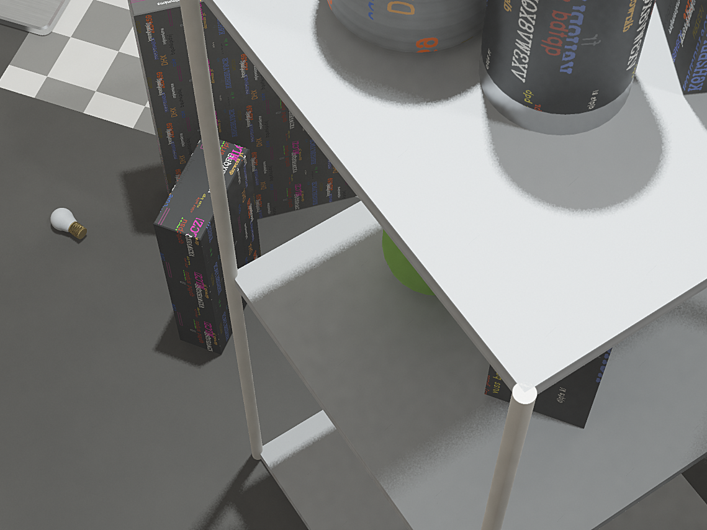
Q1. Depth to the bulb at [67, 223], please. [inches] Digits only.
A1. 49

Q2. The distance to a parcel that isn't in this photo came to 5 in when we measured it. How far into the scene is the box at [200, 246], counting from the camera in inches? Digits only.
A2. 41

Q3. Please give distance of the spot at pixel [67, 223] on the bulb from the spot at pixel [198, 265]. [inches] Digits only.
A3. 9

